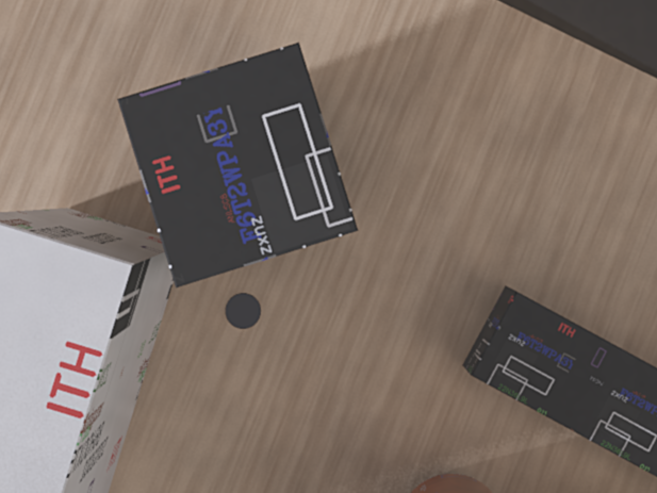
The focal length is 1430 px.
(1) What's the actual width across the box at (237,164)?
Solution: Looks like 0.069 m.
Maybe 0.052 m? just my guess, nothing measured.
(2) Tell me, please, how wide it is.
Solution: Maybe 0.069 m.
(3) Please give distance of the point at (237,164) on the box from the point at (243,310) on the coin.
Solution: Somewhere around 0.21 m.
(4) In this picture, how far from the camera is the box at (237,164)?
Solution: Around 0.521 m.
